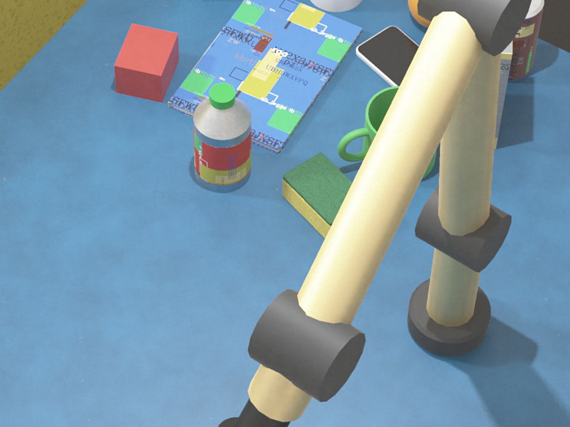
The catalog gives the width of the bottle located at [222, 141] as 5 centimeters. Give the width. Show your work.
Actual size = 5.0 cm (given)
No estimate is needed, so the answer is 5.0 cm.
